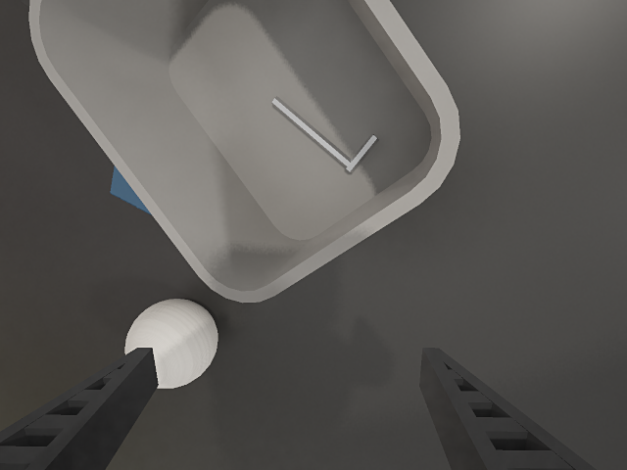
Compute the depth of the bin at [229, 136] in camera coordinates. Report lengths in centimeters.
The z-distance from the camera to the bin at [229, 136] is 18.2 cm.
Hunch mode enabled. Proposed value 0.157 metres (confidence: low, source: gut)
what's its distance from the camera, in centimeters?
Along the camera's viewing axis, the bin at [229, 136] is 18.2 cm out.
